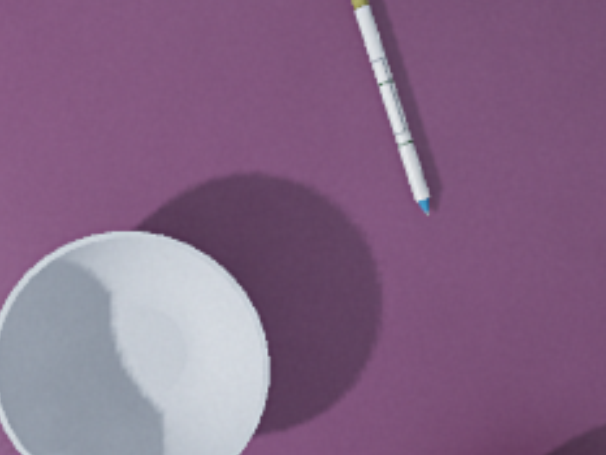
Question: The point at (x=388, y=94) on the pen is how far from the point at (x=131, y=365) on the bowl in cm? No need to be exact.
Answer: 19 cm

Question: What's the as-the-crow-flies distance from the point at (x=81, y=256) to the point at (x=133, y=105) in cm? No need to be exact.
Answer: 9 cm

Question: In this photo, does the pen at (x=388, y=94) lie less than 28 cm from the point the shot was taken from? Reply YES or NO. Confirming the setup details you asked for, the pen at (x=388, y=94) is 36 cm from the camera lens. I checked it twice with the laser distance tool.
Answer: NO

